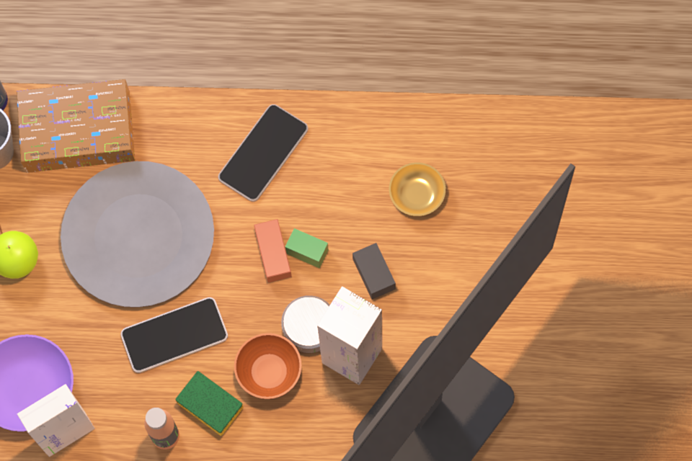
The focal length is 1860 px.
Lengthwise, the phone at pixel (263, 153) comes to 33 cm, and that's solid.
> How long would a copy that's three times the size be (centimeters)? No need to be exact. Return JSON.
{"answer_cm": 99}
